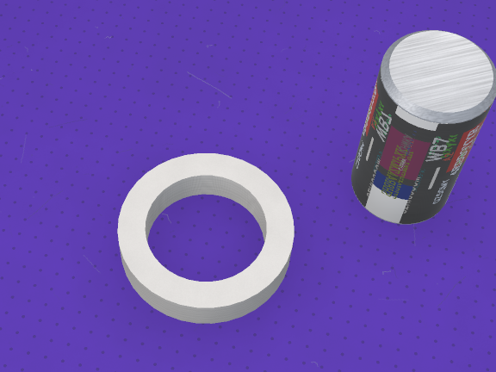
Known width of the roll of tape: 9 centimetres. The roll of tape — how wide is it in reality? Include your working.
Real size = 9.0 cm (your figure)
So the width is 9.0 cm.
